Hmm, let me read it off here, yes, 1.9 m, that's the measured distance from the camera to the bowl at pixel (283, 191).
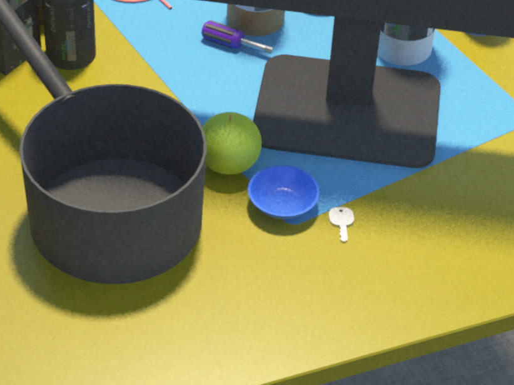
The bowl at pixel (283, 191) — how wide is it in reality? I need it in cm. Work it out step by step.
Depth = 190.0 cm (given)
Edge pixels: (248, 191), (319, 191)
Span in the image = 319 - 248 = 71 px
Focal length ~ 1430 px
Physical span = depth * span in the image / focal length = 190.0 * 71 / 1430 = 9.4 cm
